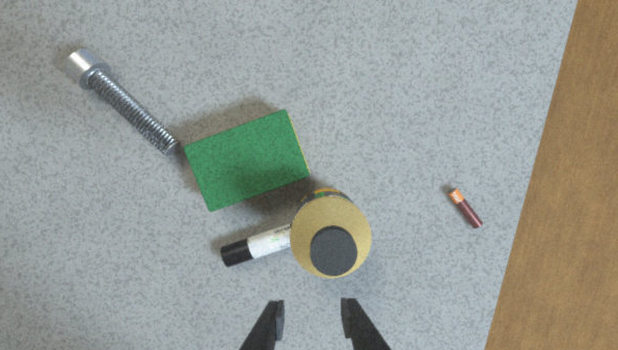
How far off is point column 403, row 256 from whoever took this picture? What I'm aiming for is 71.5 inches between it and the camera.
Approximately 13.1 inches
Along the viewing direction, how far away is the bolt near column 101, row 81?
Approximately 12.1 inches
